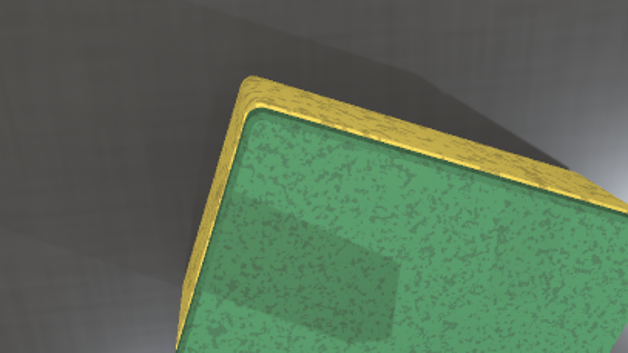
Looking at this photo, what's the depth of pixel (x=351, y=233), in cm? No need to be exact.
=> ~11cm.
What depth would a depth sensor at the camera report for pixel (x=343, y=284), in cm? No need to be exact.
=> ~11cm.
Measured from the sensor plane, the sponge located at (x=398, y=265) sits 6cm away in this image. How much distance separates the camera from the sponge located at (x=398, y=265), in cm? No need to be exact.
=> 6cm.
